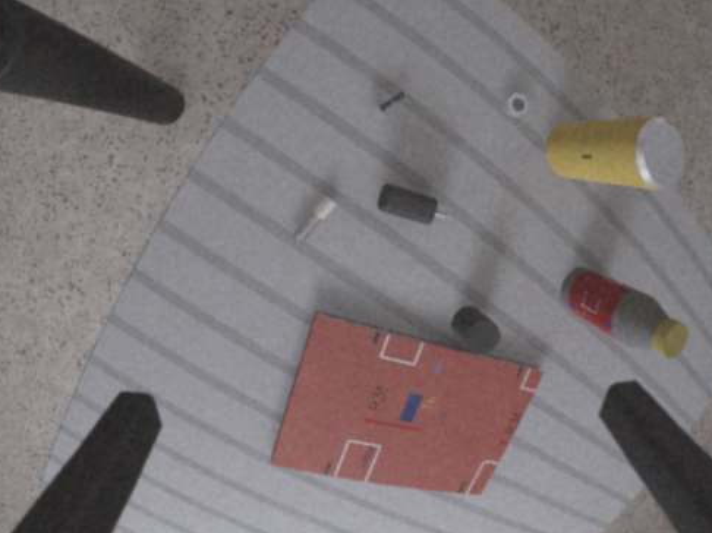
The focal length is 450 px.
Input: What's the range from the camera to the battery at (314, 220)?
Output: About 365 mm
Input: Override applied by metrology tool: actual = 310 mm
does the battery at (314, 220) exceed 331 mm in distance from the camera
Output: No
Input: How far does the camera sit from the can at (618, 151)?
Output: About 238 mm
